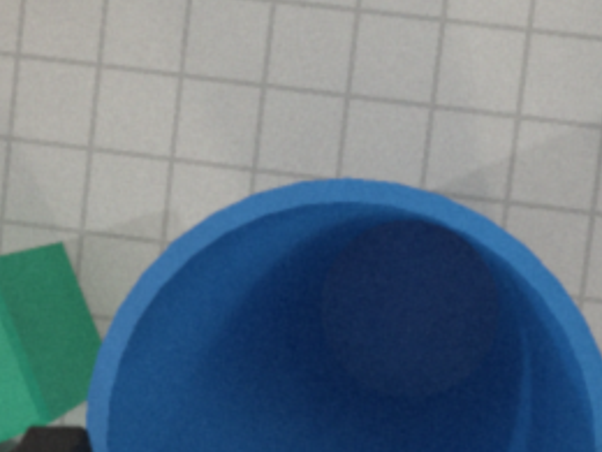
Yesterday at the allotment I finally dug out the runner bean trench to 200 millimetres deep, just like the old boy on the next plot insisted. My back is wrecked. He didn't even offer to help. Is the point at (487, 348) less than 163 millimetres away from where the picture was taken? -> No.
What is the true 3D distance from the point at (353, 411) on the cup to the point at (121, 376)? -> 89 millimetres.
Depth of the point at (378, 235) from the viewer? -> 217 millimetres.
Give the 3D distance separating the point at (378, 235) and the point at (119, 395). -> 102 millimetres.
